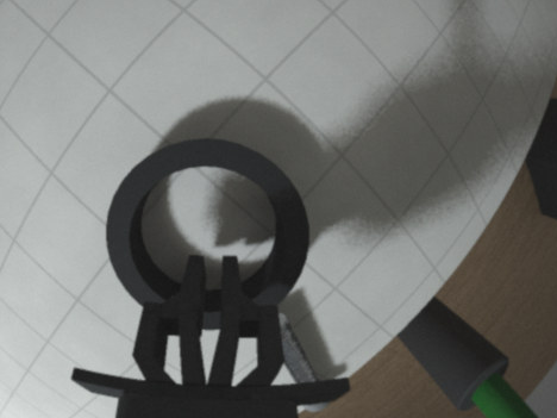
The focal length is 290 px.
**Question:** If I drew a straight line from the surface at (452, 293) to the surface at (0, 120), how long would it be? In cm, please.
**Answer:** 147.2

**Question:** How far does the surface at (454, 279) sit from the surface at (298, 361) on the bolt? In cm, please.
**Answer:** 122.8

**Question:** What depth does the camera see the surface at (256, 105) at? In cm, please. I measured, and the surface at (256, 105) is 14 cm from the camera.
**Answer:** 14

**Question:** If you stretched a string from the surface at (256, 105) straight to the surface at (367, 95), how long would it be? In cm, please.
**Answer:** 6.4

